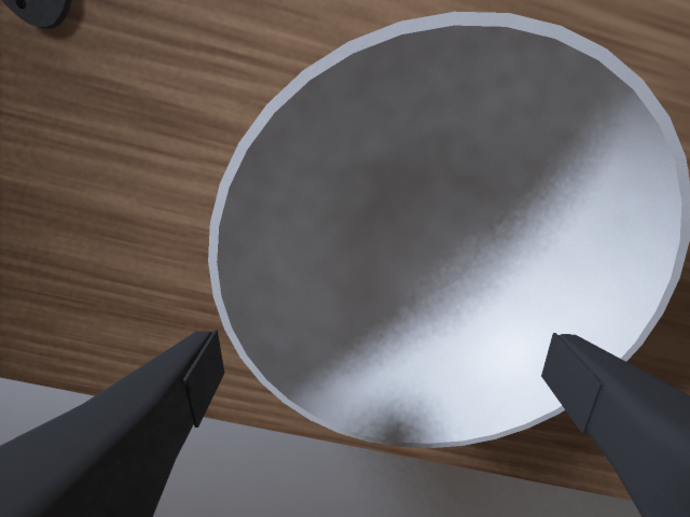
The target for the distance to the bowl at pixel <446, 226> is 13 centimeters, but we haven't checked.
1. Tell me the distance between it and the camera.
16.6 centimeters
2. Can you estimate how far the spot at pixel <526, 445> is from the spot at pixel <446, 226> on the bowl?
16.7 centimeters
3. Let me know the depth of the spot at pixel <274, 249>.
15 centimeters
